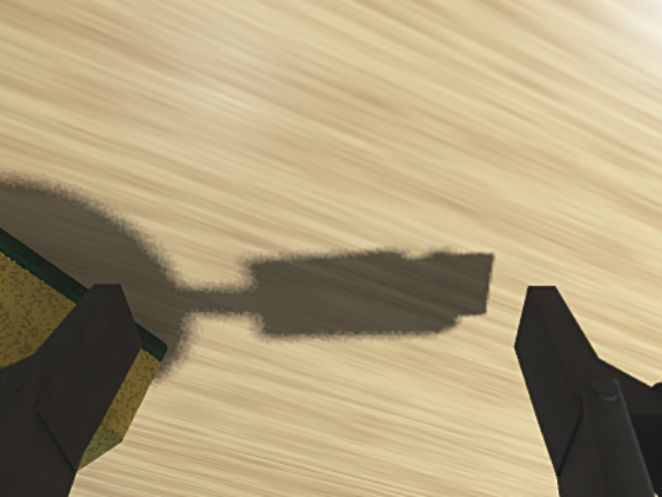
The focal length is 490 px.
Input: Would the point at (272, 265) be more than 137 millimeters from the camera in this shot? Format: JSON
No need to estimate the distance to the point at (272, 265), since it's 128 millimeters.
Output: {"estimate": false}
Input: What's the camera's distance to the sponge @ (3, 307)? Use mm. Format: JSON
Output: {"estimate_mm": 117}
